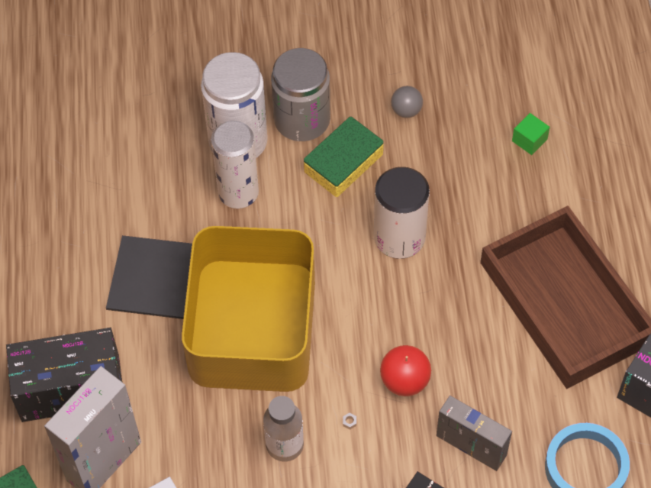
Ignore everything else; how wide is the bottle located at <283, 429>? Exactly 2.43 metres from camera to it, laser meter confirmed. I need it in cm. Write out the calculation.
Depth = 243.0 cm (from the question)
Edges: (264, 430), (302, 426)
Apparent size = sqrt((302 - 264)**2 + (430 - 426)**2) = 38 px
Focal length ~ 1640 px
Actual size = depth * apparent size / focal length = 243.0 * 38 / 1640 = 5.6 cm
